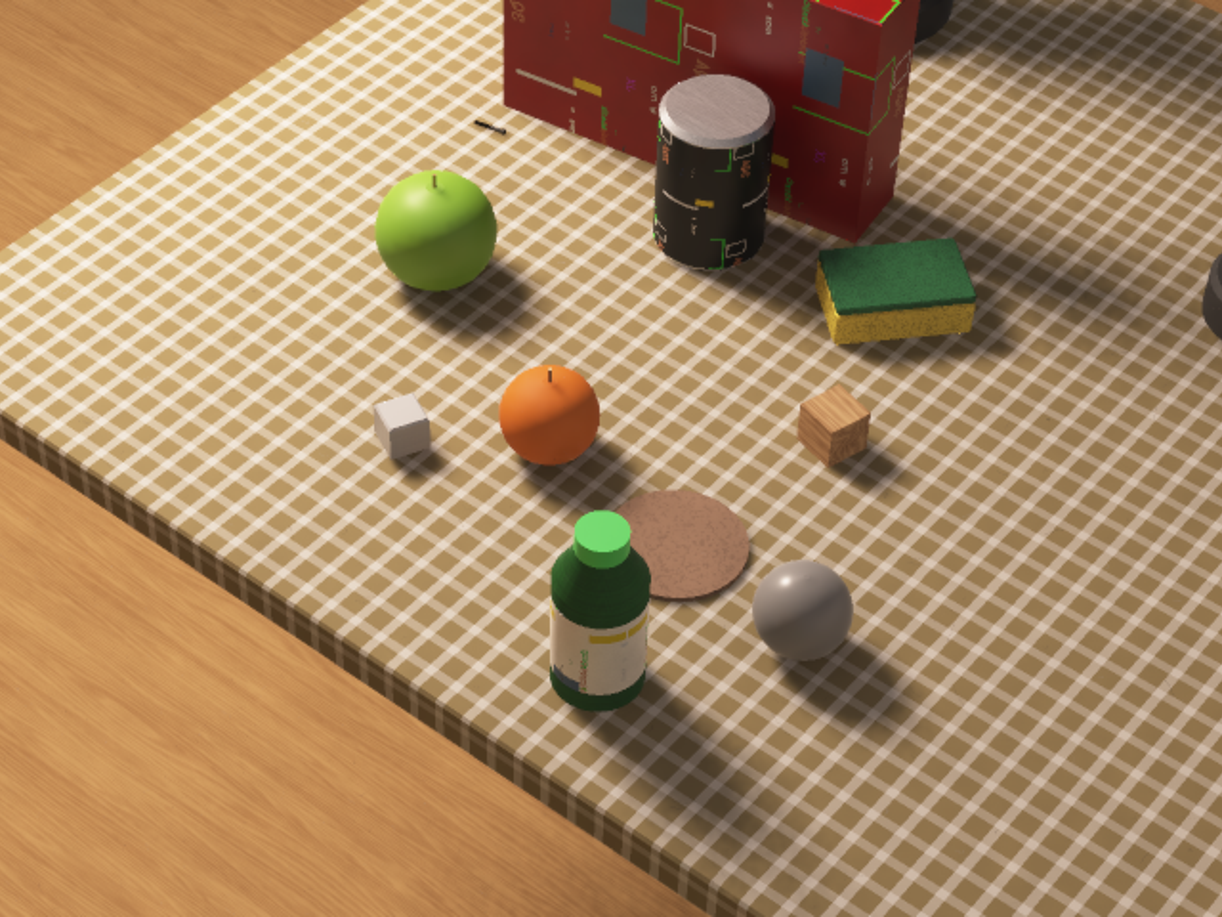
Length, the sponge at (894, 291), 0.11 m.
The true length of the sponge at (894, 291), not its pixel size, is 0.11 m.
